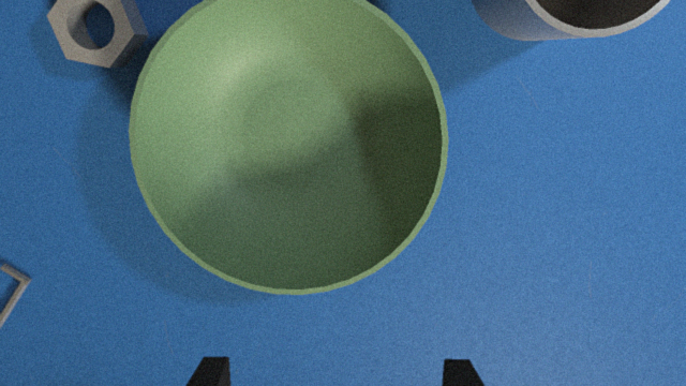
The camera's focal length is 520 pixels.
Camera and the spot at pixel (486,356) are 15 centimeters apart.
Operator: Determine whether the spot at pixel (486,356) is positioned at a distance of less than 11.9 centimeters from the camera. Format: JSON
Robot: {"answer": false}
